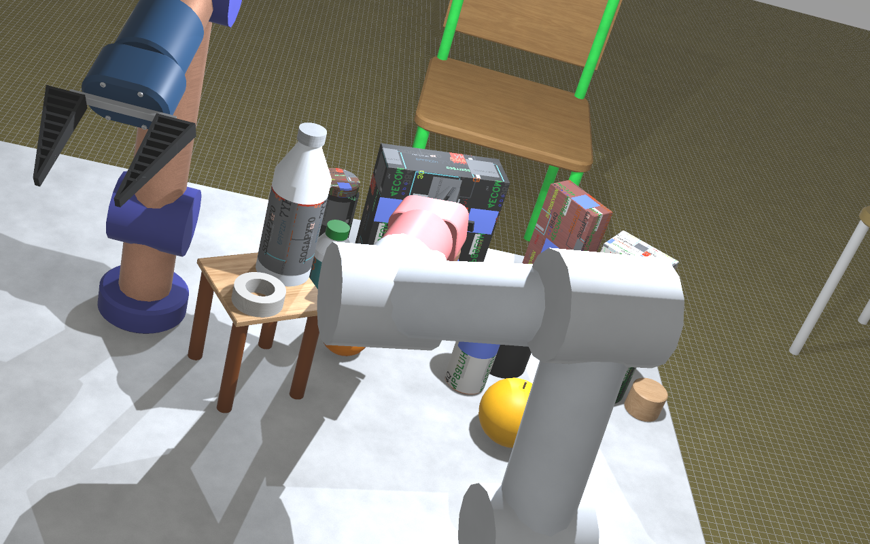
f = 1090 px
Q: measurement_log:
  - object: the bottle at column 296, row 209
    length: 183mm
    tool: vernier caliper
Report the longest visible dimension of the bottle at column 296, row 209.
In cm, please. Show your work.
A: Real size = 18.3 cm (given)
So the length is 18.3 cm.
